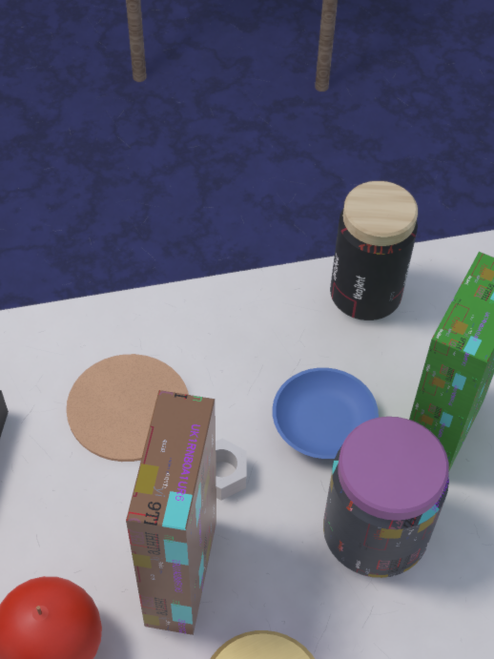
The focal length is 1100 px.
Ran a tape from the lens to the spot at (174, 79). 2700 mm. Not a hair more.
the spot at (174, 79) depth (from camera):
2700 mm.
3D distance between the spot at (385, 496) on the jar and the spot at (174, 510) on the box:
186 mm.
